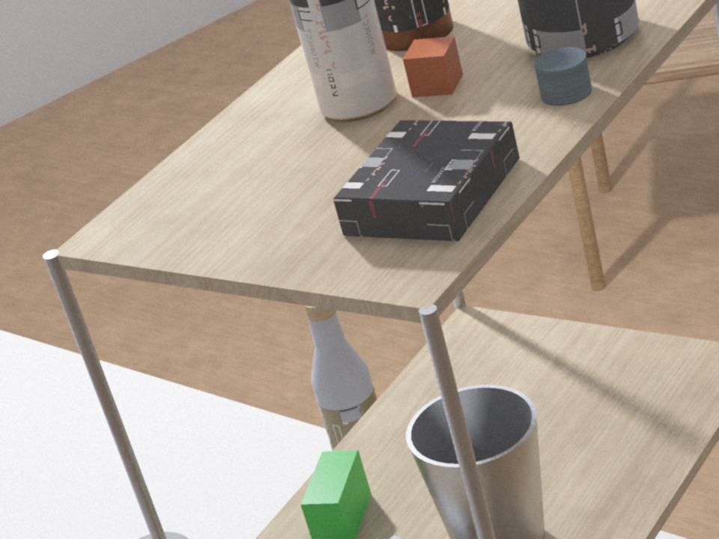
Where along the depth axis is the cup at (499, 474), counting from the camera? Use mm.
1153mm

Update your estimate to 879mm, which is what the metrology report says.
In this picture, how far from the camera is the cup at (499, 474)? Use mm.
879mm

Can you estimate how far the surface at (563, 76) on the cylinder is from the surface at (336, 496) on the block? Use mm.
271mm

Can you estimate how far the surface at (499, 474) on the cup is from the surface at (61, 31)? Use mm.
2961mm

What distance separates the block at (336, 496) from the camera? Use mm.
958mm

